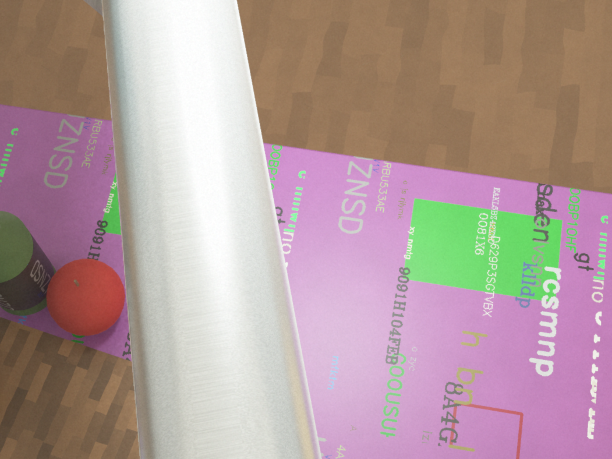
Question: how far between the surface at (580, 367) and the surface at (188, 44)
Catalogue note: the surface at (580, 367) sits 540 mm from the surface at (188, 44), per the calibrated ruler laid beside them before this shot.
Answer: 540 mm

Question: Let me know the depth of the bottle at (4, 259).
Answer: Approximately 817 mm

